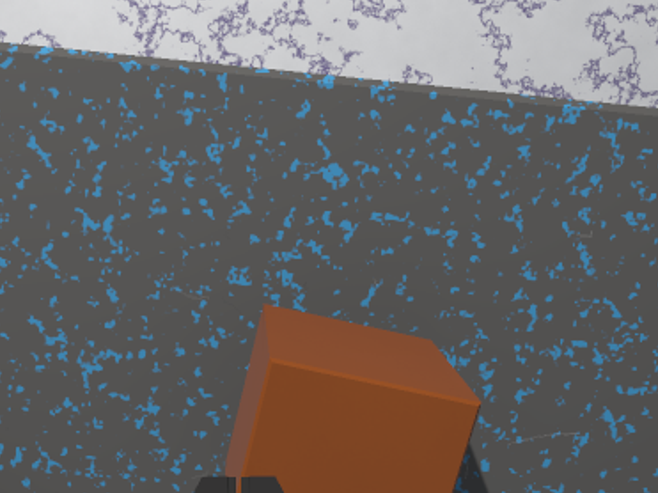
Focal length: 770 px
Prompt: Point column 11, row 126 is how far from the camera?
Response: 175 mm.

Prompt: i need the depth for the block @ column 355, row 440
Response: 152 mm.

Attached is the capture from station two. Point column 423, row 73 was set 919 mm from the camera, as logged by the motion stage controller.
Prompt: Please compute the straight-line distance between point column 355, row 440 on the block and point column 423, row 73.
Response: 810 mm.

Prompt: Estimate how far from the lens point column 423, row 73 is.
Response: 919 mm.

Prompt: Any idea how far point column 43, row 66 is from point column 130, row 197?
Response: 36 mm.

